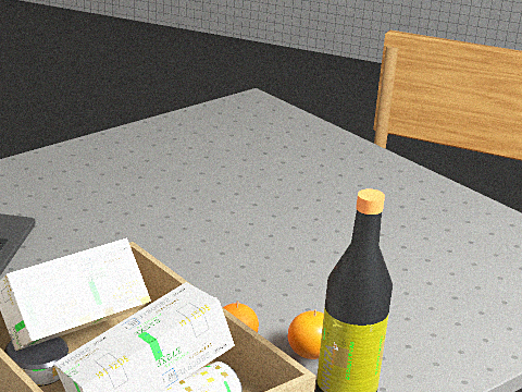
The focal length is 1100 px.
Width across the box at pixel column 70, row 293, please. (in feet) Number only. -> 0.3
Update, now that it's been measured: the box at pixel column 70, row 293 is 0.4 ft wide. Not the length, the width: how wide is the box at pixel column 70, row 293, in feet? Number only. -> 0.4
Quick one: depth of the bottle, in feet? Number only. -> 5.4
